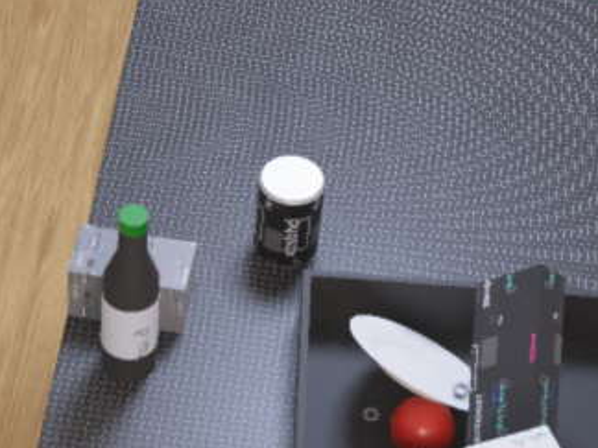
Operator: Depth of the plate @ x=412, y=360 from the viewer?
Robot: Approximately 261 cm
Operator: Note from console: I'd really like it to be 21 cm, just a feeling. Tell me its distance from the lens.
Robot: Approximately 261 cm
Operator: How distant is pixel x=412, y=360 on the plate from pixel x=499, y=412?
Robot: Approximately 16 cm
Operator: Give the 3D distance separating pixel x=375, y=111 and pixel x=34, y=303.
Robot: Approximately 110 cm
